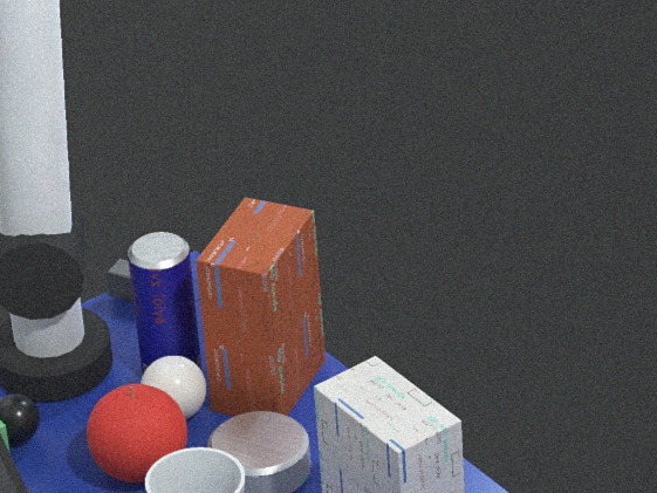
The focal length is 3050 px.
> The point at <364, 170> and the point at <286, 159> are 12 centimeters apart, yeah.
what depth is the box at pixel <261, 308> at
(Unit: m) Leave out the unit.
2.47
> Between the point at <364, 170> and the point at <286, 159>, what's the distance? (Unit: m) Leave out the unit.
0.12
